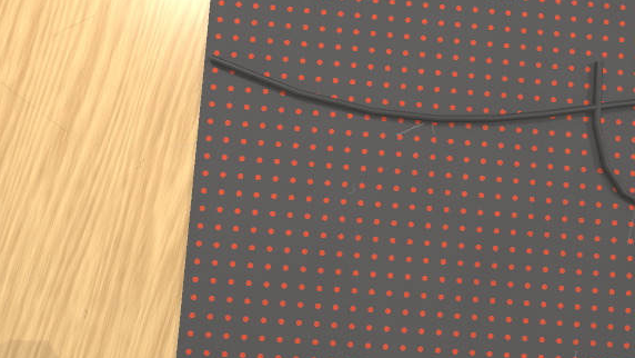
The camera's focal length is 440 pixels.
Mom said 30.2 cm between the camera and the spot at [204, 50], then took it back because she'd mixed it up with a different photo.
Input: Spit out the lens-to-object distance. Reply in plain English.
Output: The depth of the spot at [204, 50] is 24.7 cm.
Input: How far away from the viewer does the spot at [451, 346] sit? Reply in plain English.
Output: The camera is separated from the spot at [451, 346] by 23.8 cm.
